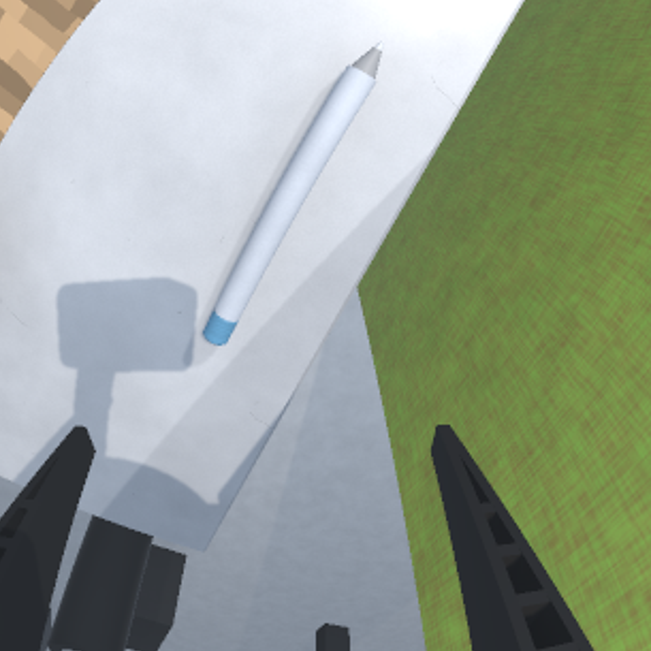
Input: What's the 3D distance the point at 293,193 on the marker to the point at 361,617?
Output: About 233.2 cm.
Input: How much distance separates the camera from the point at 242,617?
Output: About 193.1 cm.
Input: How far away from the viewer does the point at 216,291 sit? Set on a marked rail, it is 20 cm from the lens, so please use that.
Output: 20 cm.
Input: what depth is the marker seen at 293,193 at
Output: About 16.9 cm.
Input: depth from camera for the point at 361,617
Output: About 205.2 cm.
